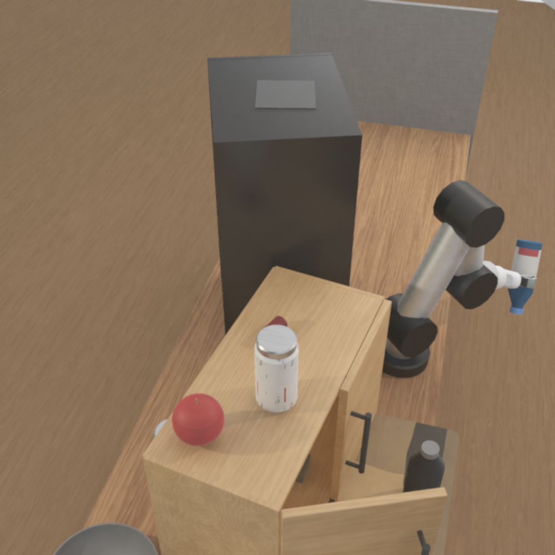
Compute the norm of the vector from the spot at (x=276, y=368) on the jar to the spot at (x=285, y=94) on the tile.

About 547 mm

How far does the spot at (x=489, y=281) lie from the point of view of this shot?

About 1516 mm

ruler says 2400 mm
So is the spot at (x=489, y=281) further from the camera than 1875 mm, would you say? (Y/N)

Y

